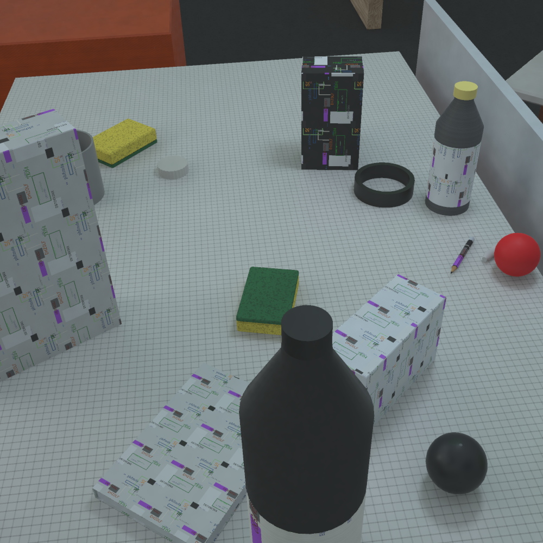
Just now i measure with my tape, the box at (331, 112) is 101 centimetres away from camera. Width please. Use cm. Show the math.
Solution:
Distance = 101.0 cm (your figure)
Edge pixels: (301, 113), (361, 113)
Size in the image = 361 - 301 = 60 px
Focal length ≈ 680 px
Physical size = distance · size in the image / focal length = 101.0 · 60 / 680 = 8.9 cm
